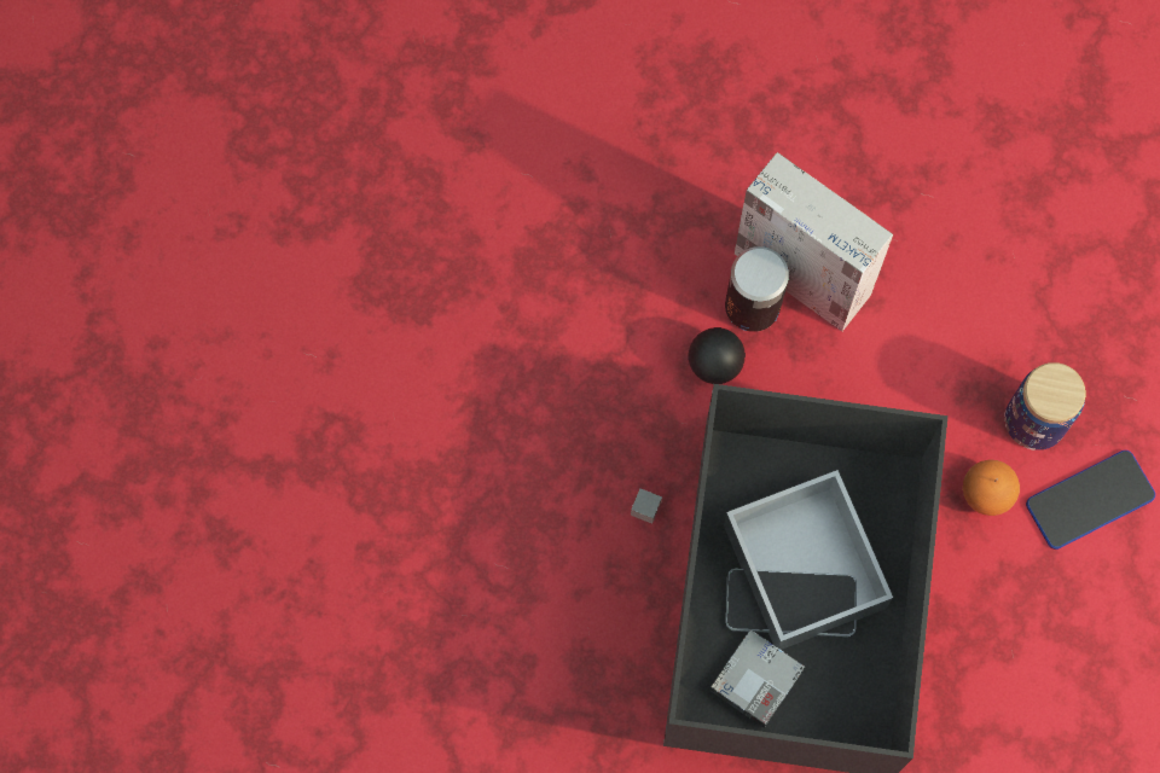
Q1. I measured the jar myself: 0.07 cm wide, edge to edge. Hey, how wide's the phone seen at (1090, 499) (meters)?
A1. 0.07 metres.

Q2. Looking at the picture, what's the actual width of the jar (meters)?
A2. It looks closer to 0.07 metres, so I'd double-check that 0.07 cm.

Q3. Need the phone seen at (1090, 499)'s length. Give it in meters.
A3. 0.14 metres.

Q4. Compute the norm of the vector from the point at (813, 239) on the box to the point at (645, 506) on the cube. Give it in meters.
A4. 0.37 metres.

